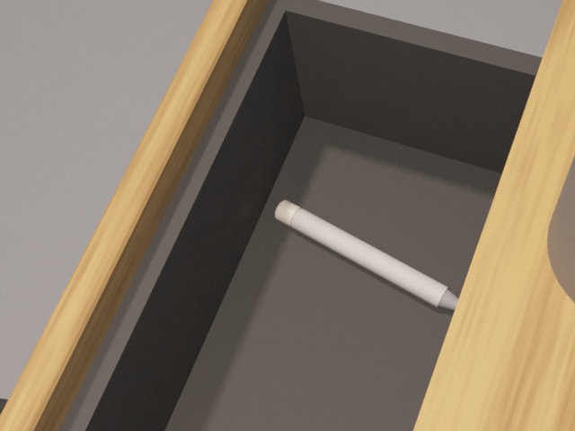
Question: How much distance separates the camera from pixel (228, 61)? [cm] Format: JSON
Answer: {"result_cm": 32.6}

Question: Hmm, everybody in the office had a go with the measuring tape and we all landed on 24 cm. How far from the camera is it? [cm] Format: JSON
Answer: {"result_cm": 24}

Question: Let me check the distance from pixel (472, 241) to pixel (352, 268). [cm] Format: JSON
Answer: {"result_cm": 3.8}

